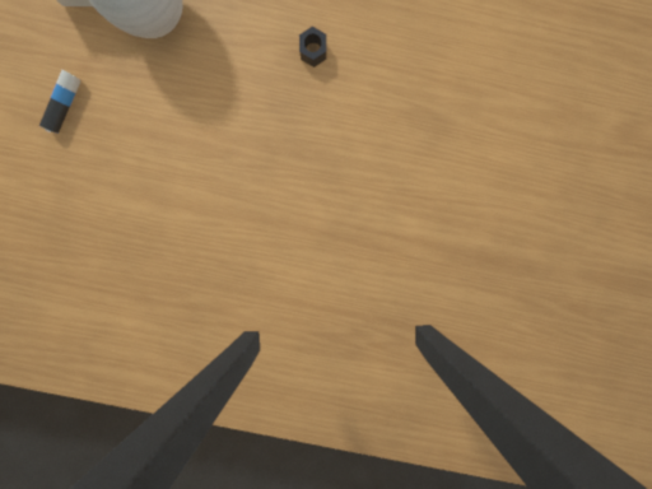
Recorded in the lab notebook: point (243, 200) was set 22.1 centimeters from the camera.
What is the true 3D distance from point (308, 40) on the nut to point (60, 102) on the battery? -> 20.1 centimeters
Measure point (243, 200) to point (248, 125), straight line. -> 6.2 centimeters
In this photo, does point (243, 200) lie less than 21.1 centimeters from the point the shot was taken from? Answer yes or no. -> no
